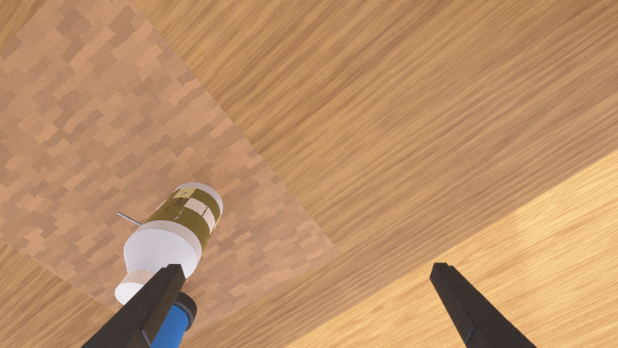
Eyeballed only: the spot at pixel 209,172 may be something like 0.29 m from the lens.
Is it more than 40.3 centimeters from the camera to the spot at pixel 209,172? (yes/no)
no
